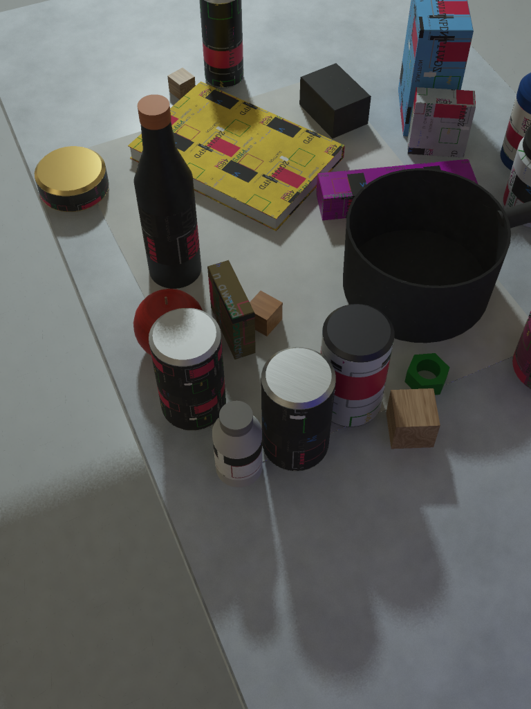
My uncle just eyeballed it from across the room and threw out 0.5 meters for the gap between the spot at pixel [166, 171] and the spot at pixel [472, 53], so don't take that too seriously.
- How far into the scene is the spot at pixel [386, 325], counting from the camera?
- 0.8 meters
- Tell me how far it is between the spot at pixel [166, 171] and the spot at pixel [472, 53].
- 0.59 meters
